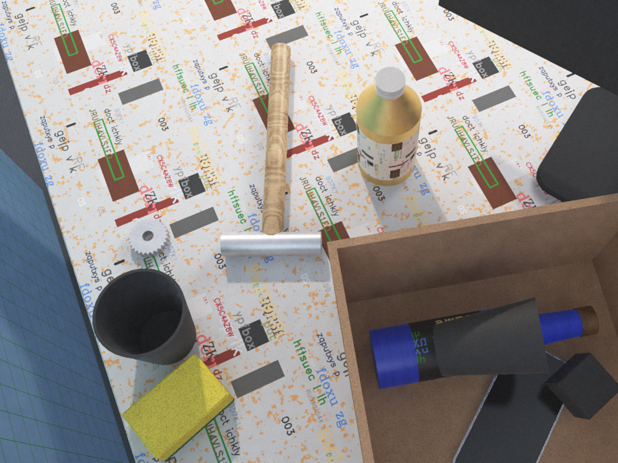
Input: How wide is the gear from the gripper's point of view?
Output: 4.4 centimeters.
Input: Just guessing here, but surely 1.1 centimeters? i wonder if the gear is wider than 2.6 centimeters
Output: Yes.
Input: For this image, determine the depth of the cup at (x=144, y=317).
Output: 71.6 centimeters.
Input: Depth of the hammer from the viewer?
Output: 76.8 centimeters.
